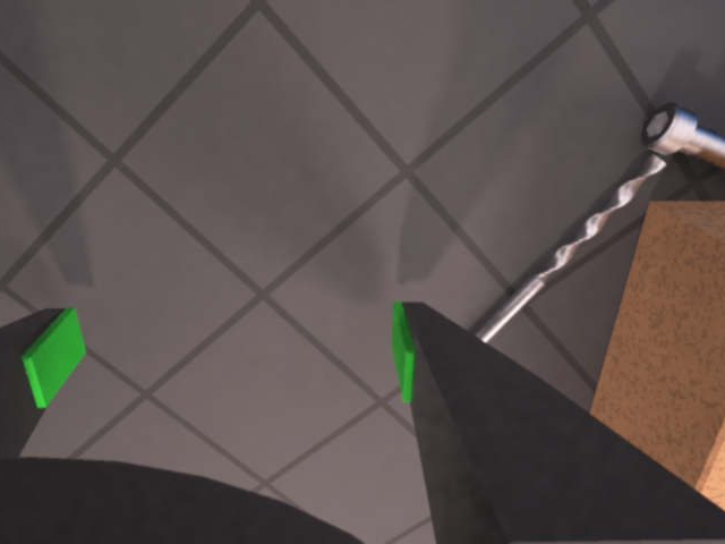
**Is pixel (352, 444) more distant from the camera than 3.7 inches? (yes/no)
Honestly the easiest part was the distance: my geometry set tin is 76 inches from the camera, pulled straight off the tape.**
yes

